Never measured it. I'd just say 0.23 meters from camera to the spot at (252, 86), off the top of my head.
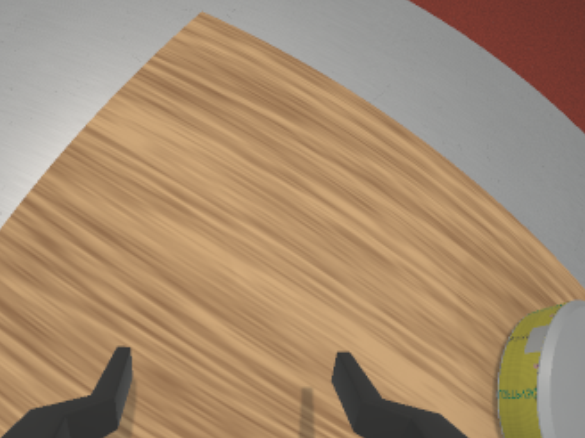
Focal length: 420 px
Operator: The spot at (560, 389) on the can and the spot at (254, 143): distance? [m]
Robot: 0.178
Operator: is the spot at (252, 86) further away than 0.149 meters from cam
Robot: Yes
